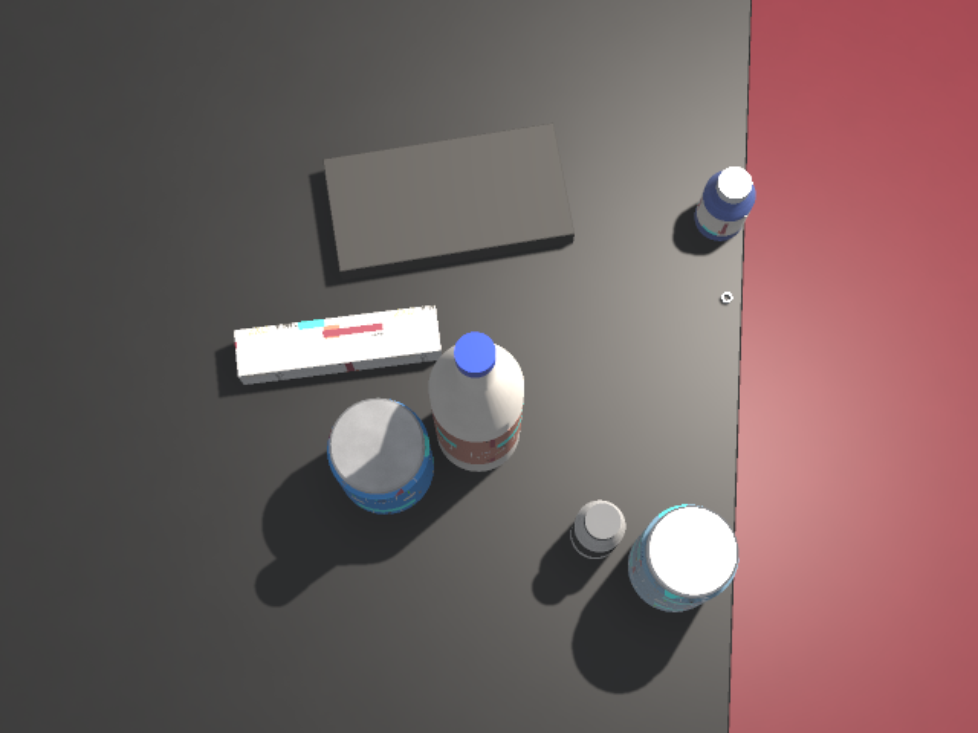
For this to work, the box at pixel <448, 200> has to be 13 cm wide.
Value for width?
11.6 cm
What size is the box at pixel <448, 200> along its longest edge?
21.8 cm
